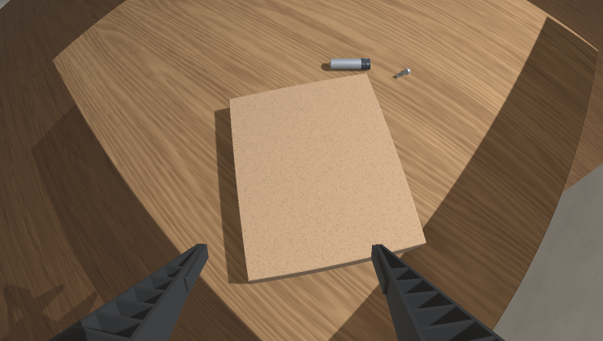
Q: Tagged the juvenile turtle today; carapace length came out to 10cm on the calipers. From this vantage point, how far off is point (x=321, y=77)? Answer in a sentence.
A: In camera coordinates, point (x=321, y=77) has a depth of 39.2cm.
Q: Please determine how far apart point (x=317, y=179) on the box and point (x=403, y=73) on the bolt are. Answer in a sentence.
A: Between point (x=317, y=179) on the box and point (x=403, y=73) on the bolt, the distance is 18.9cm.
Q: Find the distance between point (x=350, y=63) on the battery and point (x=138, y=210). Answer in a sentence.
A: Point (x=350, y=63) on the battery and point (x=138, y=210) are 100.4cm apart.
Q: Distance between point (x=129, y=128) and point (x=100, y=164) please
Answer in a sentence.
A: In the real scene, point (x=129, y=128) and point (x=100, y=164) are separated by 101.8cm, point to point.
